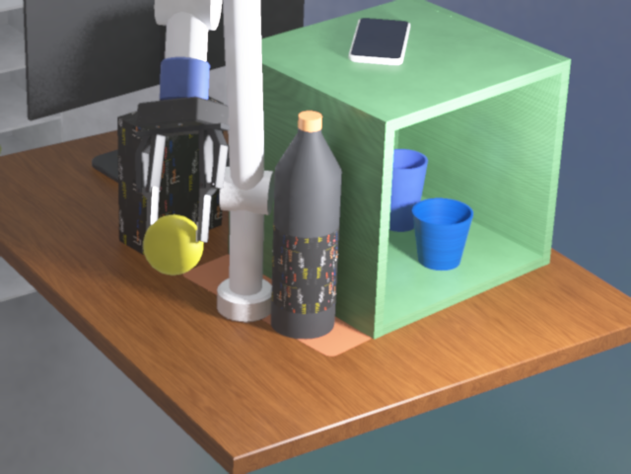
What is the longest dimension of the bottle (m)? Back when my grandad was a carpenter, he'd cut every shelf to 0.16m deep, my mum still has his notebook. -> I make the bottle about 0.32m.
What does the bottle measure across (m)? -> About 0.09m across.
